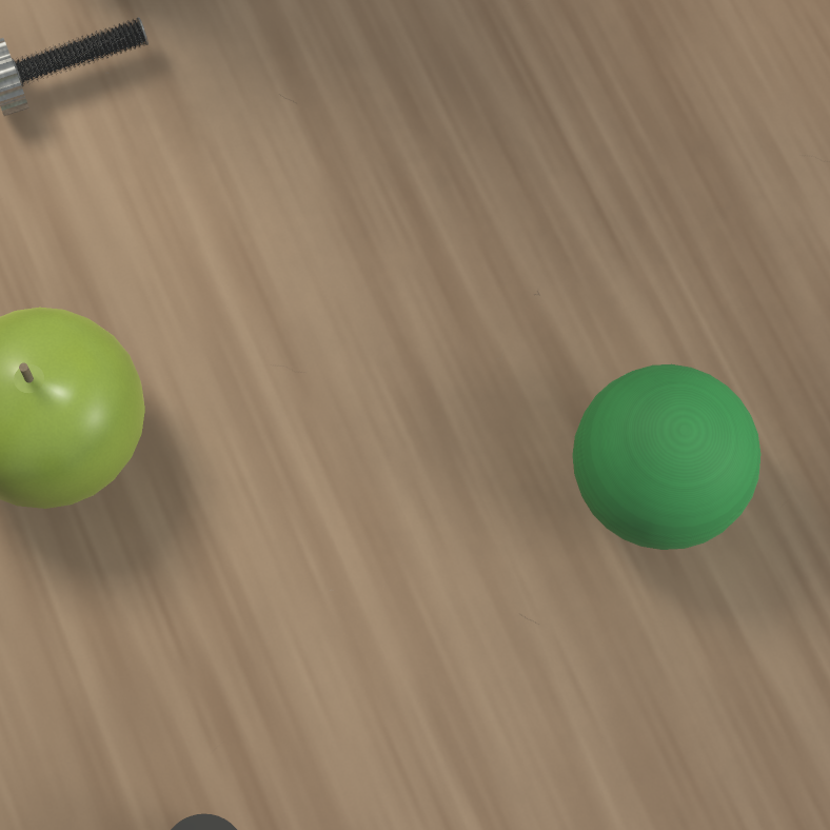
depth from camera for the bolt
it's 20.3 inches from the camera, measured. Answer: 20.3 inches
